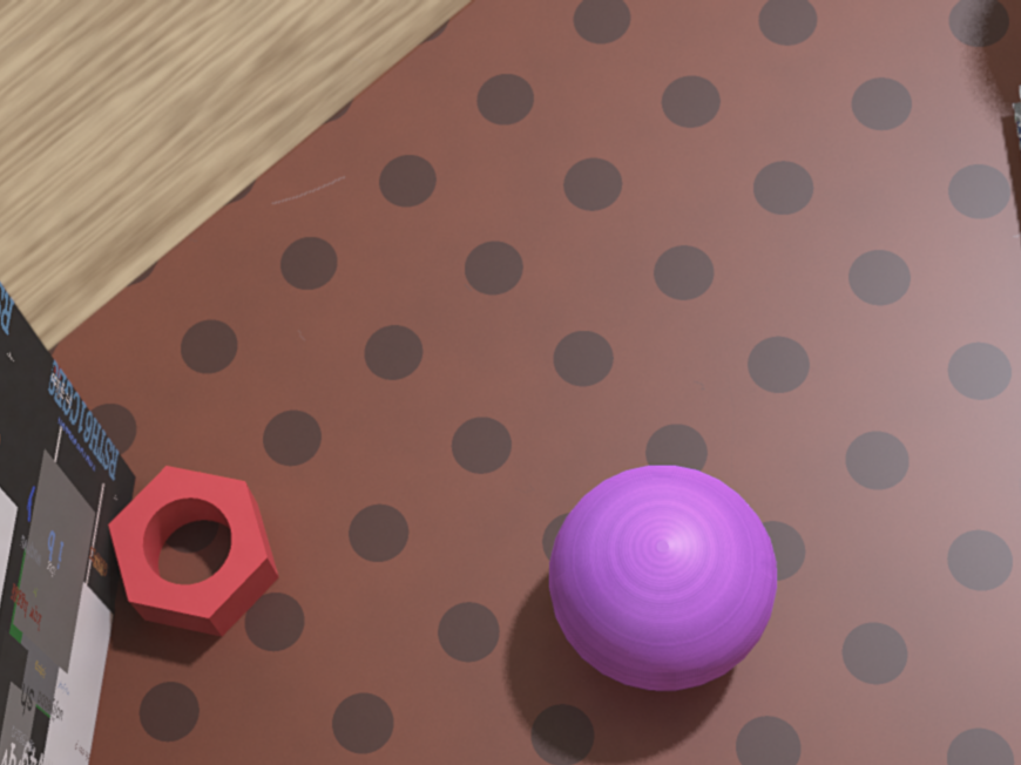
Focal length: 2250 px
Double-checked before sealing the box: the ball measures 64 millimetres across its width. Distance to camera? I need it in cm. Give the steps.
Actual span = 6.4 cm (as stated)
Edge pixels: (549, 577), (776, 577)
Span in pixels = 776 - 549 = 227 px
Depth = focal length · actual span / span in pixels = 2250 · 6.4 / 227 = 63.4 cm
